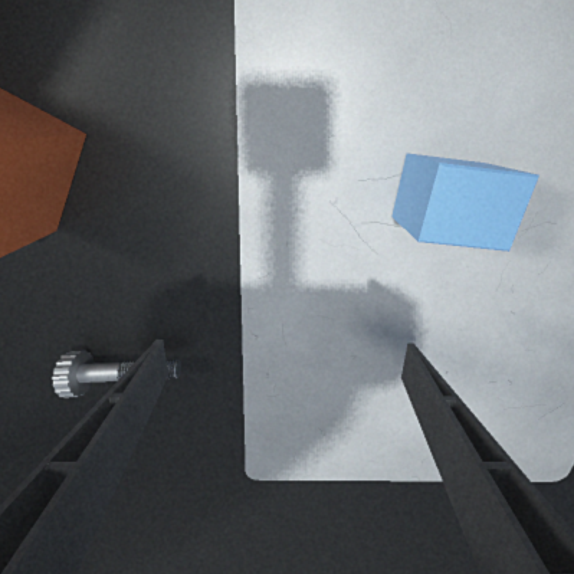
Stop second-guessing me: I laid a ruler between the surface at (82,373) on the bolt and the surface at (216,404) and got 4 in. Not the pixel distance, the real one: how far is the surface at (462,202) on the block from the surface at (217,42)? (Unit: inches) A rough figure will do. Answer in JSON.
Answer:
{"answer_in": 6}
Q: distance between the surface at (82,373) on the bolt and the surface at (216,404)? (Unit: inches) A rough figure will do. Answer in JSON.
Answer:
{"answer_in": 4}
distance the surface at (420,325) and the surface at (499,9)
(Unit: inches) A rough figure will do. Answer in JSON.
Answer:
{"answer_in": 8}
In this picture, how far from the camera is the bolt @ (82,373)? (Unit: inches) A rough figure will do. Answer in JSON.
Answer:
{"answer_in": 10}
